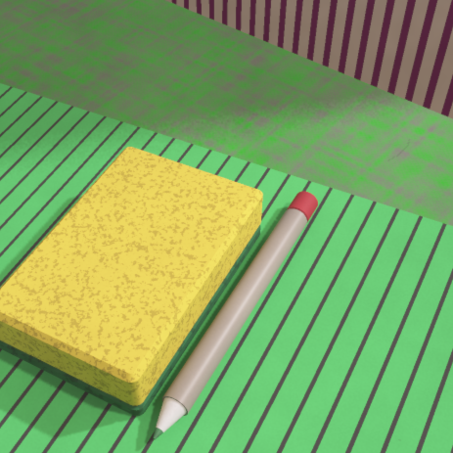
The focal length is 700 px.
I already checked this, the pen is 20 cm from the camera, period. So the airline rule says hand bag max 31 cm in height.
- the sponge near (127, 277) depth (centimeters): 20
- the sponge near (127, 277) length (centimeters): 8
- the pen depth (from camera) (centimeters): 20
